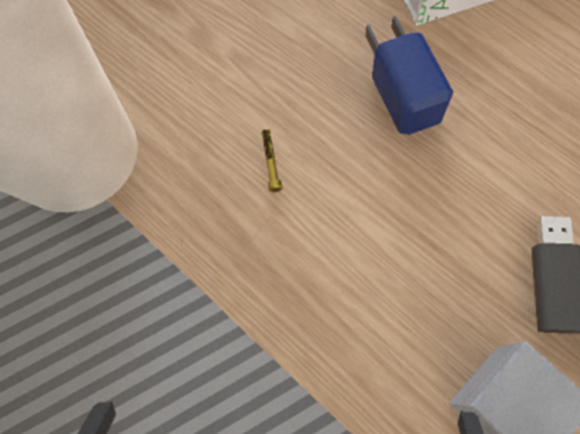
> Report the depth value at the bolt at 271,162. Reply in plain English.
The depth is 19.7 centimeters.
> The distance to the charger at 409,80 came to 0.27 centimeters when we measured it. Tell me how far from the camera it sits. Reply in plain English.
I think there's been a mix-up: it looks like 18.5 centimeters, not 0.27 centimeters.
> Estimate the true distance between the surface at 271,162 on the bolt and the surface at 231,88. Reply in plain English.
They're about 4.6 centimeters apart.
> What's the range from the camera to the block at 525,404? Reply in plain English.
Roughly 13.2 centimeters.
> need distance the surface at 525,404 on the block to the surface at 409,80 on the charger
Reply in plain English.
Roughly 12.8 centimeters in a straight line.
